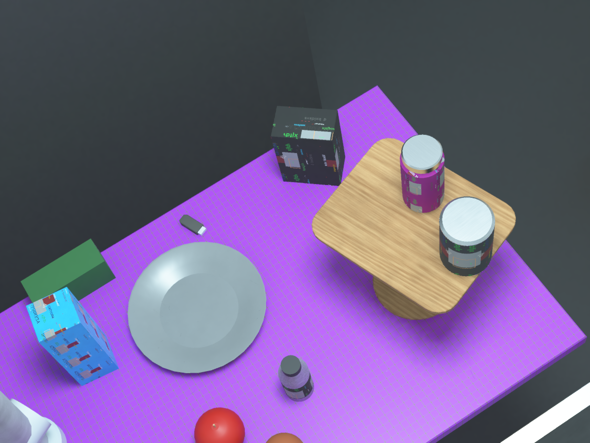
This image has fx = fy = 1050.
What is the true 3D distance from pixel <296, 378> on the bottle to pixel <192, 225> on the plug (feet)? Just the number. 1.2
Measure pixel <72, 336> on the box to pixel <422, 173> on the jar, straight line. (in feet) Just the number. 1.9
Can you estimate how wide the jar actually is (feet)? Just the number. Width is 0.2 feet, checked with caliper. 0.2
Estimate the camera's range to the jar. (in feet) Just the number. 4.8
